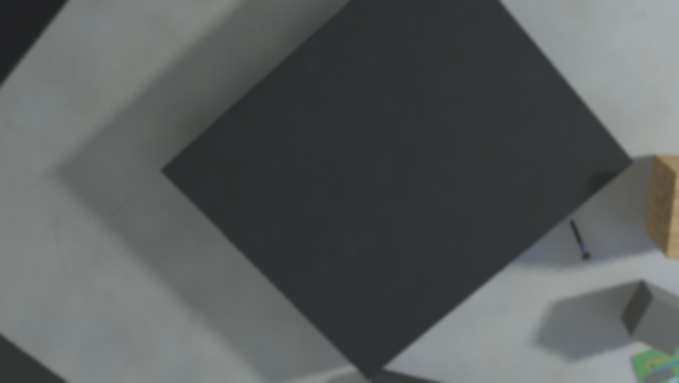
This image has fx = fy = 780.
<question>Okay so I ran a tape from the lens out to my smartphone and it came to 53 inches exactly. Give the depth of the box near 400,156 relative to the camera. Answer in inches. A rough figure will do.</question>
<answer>17 inches</answer>
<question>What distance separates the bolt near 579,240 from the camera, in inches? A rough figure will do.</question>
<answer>18 inches</answer>
